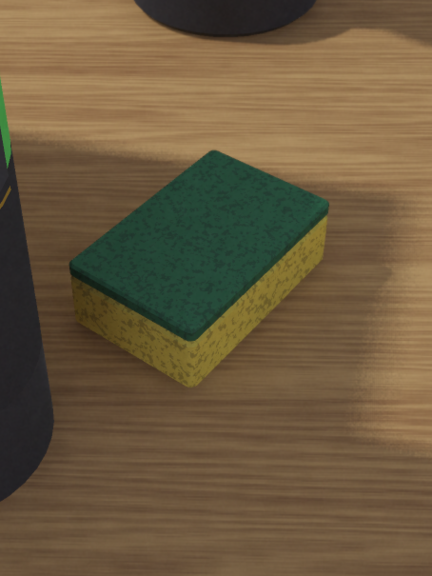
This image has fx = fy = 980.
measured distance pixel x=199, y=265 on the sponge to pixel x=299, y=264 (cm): 5
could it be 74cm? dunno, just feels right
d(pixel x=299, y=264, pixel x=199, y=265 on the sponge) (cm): 5
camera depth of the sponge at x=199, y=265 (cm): 35
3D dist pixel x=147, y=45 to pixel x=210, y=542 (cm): 30
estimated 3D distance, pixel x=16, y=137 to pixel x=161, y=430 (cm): 19
